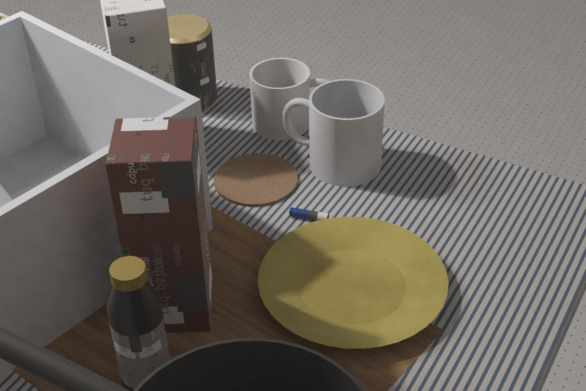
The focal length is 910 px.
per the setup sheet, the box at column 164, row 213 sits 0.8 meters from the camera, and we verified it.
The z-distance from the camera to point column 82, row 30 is 3.27 meters.
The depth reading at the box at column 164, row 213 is 0.8 meters.
